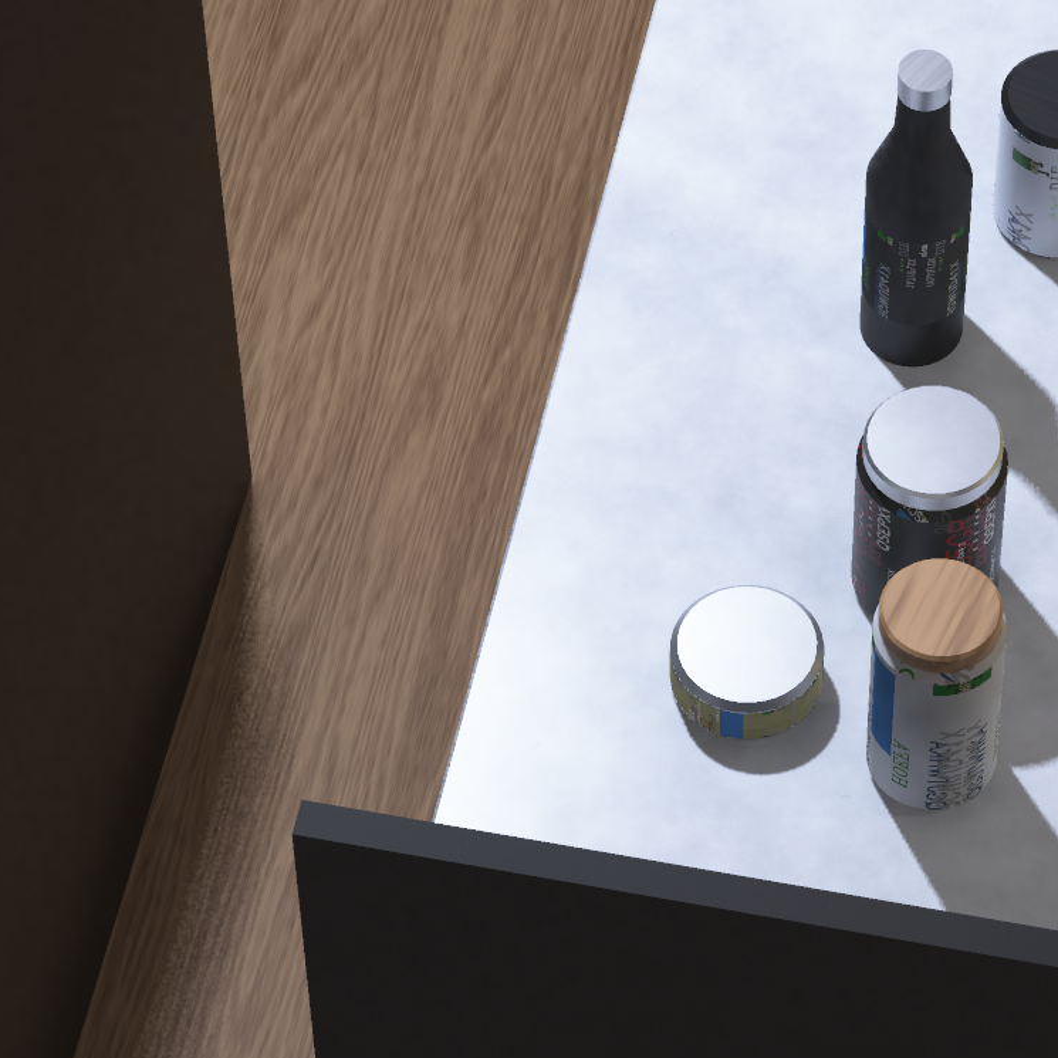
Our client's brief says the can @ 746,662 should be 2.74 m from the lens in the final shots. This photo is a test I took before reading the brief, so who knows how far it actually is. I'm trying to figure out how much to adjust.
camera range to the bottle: 3.2 m
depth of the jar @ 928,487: 3.1 m
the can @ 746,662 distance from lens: 3.15 m
